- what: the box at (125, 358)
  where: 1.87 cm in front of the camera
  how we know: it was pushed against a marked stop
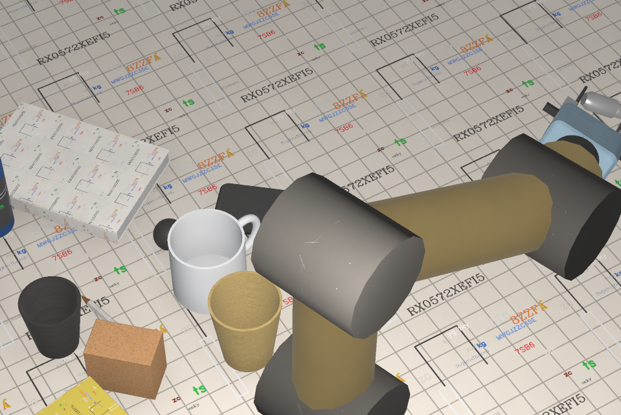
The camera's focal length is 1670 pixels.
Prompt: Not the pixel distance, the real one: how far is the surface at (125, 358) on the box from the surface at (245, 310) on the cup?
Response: 0.16 m.

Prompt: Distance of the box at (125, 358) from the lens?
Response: I think there's been a mix-up: it looks like 1.87 m, not 1.87 cm.

